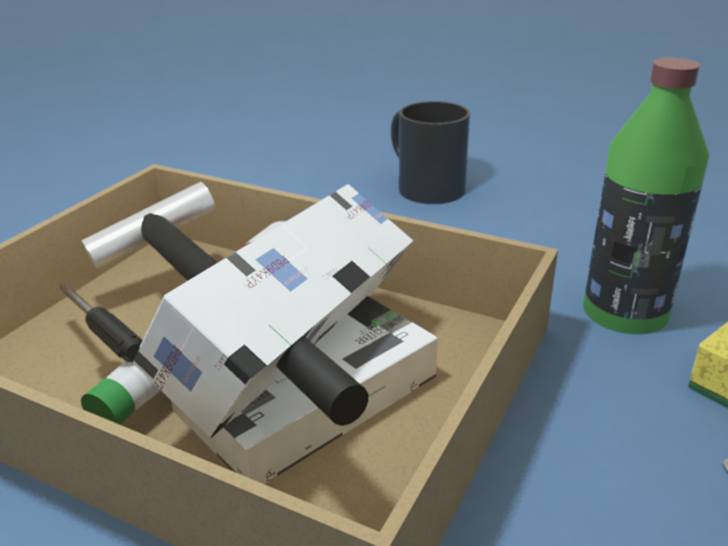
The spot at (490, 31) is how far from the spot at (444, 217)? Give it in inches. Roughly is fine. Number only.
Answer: 34
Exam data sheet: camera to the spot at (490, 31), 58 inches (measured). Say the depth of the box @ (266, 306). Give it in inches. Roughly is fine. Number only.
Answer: 16
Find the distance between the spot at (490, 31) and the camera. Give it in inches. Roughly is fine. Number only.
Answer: 58
